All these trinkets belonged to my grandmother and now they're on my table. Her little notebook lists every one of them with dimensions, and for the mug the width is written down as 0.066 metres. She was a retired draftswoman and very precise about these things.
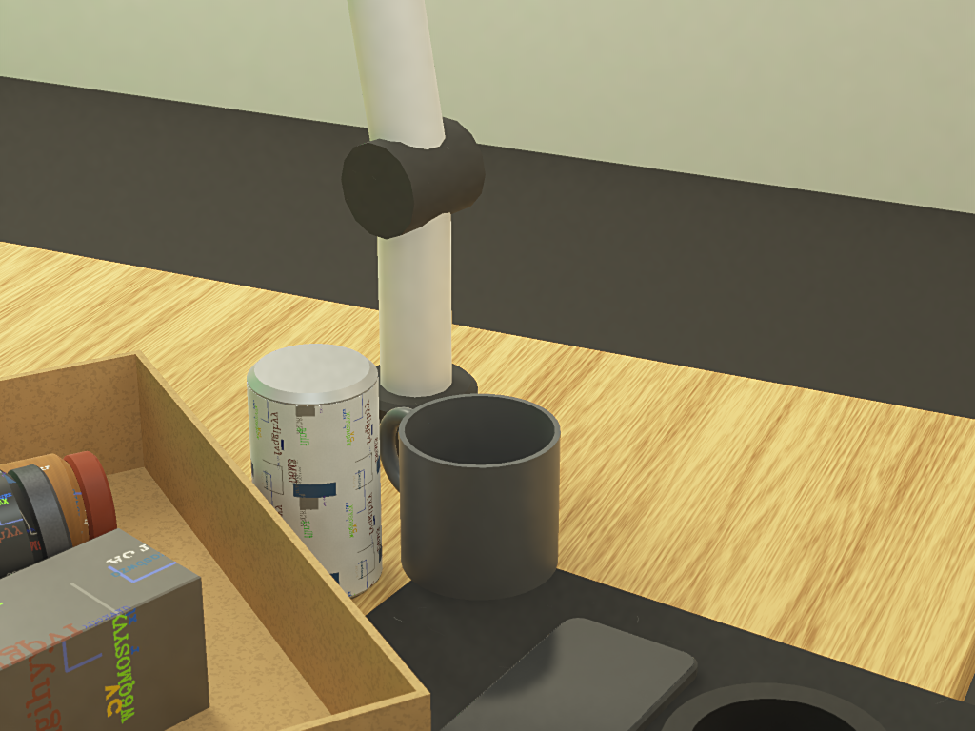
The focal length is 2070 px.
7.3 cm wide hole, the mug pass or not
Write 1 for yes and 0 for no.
1
